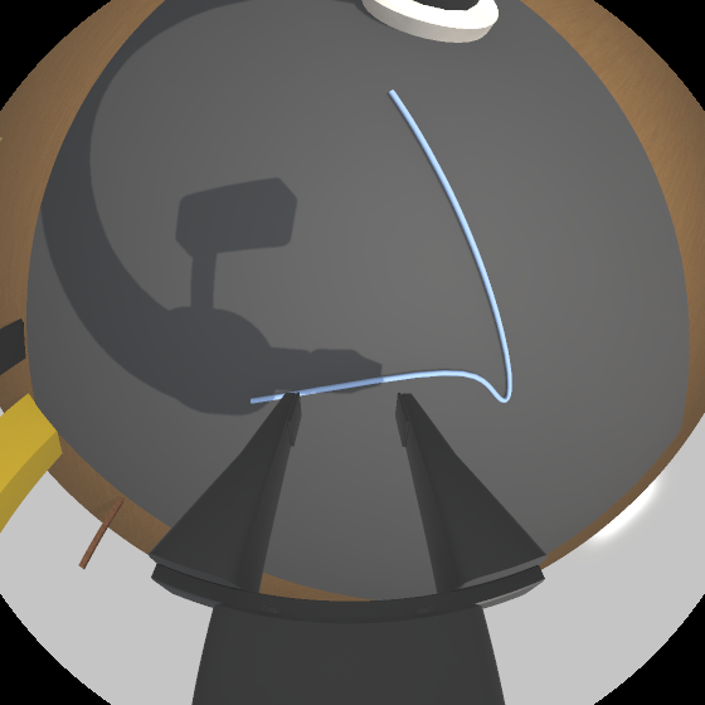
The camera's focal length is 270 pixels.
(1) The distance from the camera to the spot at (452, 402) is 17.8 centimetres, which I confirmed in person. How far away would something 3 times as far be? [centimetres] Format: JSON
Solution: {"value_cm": 53.4}
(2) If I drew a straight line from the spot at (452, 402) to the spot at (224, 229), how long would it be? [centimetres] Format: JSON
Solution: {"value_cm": 18.7}
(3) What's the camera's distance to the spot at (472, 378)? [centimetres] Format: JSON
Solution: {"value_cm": 16.6}
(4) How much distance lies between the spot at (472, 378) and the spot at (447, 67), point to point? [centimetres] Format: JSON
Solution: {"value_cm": 20.7}
